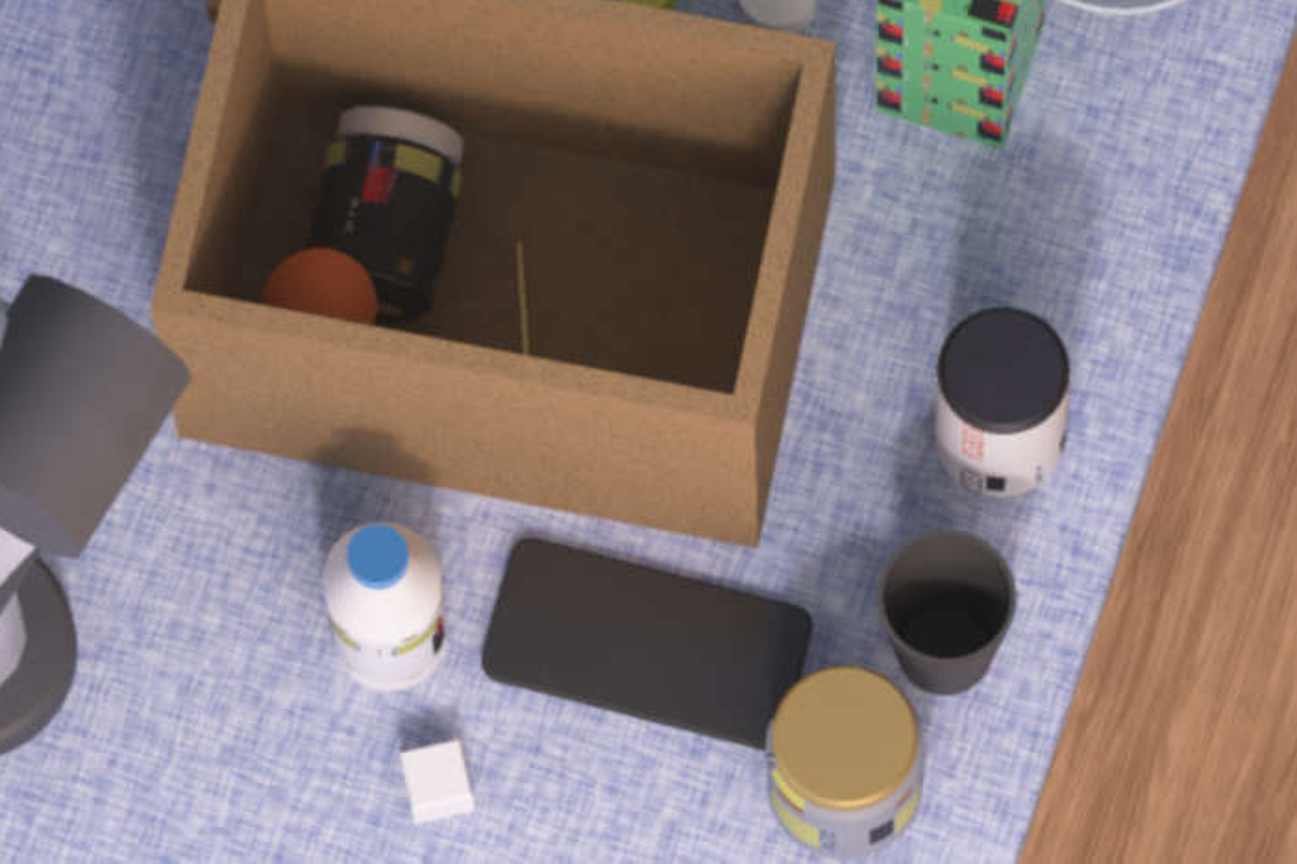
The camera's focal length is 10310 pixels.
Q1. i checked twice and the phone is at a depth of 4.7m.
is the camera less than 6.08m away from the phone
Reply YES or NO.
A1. YES

